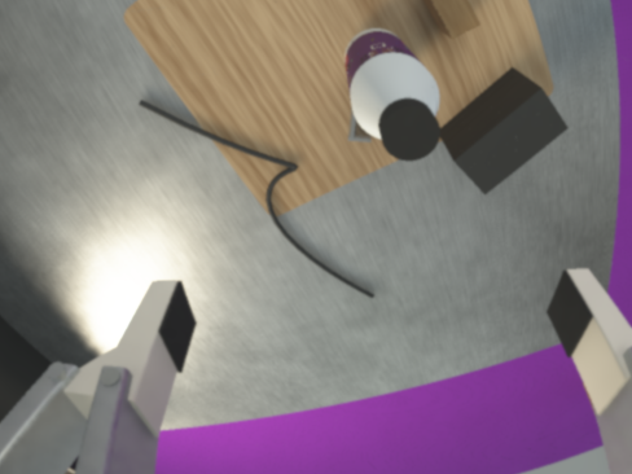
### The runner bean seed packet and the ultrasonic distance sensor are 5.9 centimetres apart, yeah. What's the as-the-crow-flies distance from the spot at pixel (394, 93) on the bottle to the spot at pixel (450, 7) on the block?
As the crow flies, the spot at pixel (394, 93) on the bottle to the spot at pixel (450, 7) on the block is 12.9 centimetres.

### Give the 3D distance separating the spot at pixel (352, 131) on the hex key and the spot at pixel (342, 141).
Going straight from the spot at pixel (352, 131) on the hex key to the spot at pixel (342, 141) covers 1.7 centimetres.

